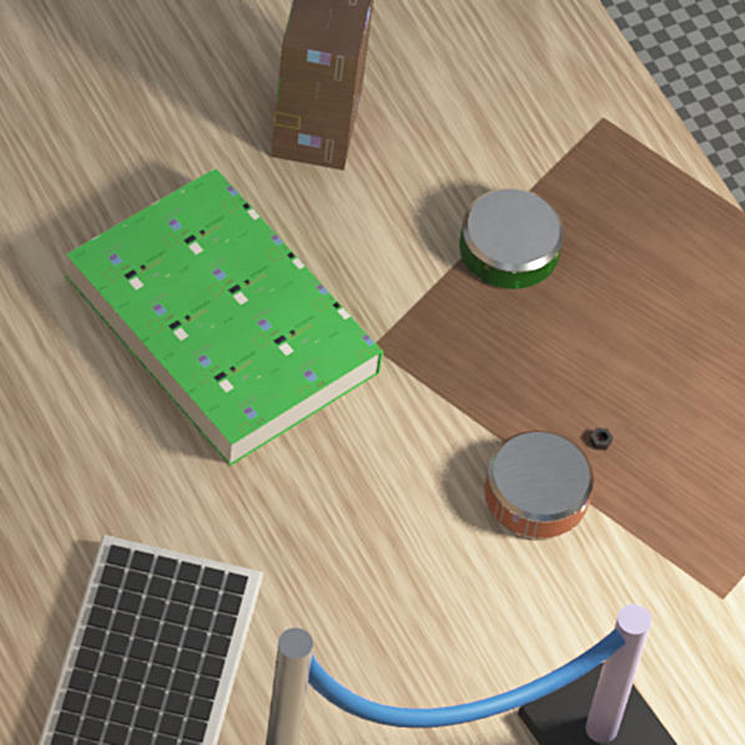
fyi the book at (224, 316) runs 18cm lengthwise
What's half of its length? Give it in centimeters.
It works out to 9cm.

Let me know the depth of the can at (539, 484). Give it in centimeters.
It's 218cm away.

